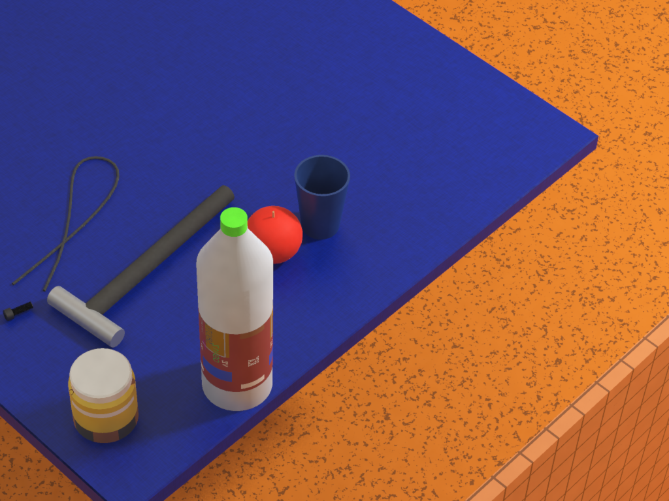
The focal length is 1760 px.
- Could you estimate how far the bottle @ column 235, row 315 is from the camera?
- Roughly 2.02 m
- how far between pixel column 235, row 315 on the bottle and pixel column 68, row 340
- Roughly 0.31 m
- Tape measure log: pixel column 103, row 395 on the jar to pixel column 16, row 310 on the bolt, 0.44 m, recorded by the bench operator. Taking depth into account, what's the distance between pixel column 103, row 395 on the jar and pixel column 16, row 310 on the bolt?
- 0.44 m
